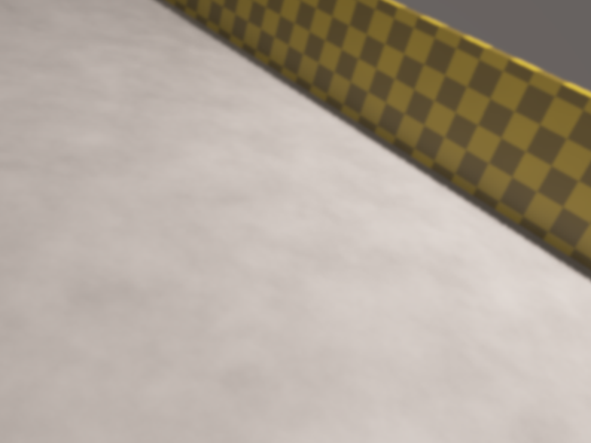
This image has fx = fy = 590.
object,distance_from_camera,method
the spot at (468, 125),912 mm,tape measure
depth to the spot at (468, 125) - 912 mm
